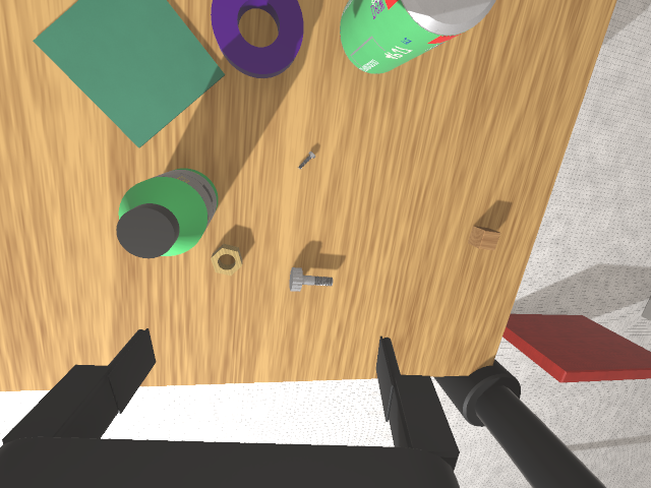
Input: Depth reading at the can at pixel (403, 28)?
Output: The depth is 7.4 inches.
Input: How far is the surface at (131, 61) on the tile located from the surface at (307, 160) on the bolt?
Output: About 6.2 inches, straight-line.
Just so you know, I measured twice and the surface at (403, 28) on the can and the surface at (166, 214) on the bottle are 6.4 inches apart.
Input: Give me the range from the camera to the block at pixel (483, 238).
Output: The depth is 12.4 inches.
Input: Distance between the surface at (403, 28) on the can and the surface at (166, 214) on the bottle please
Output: It comes to 6.4 inches.
